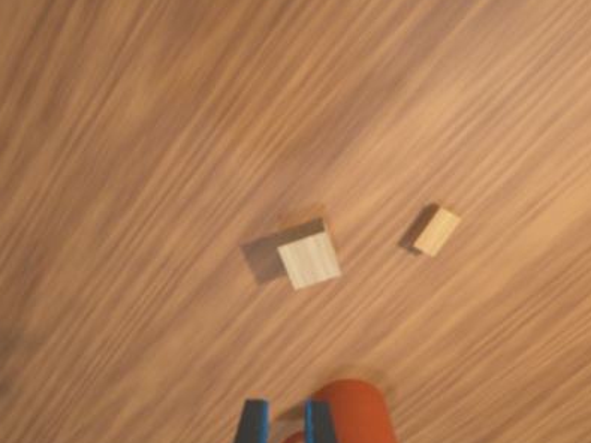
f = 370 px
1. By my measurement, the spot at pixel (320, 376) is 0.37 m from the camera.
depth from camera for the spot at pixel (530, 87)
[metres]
0.288 m
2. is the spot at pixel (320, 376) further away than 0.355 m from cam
yes
